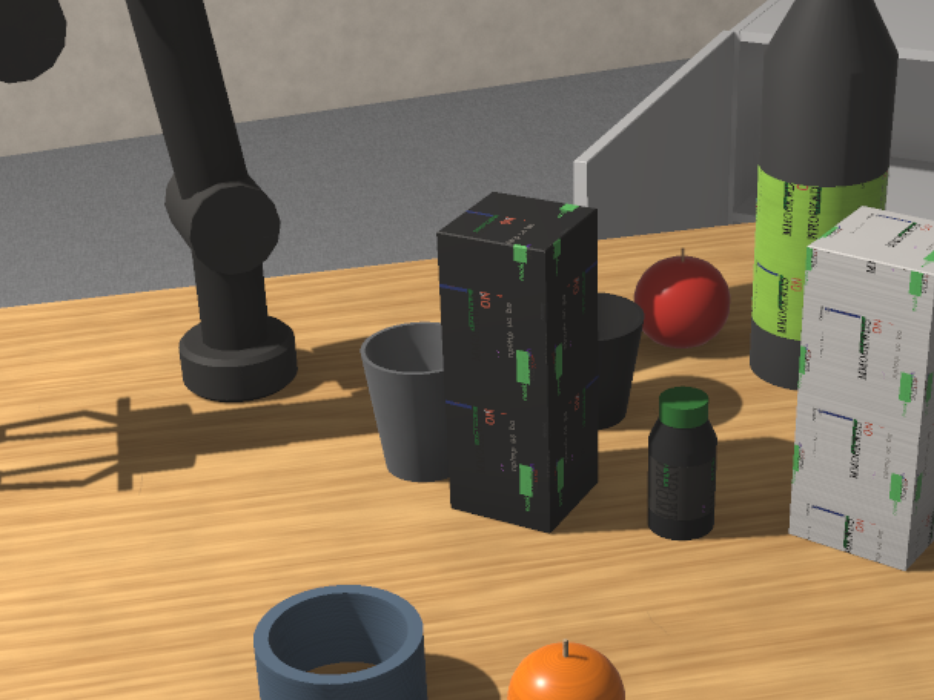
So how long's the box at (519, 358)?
It's about 8.1 inches long.
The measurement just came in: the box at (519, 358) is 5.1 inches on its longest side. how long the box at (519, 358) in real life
It's 5.1 inches long.
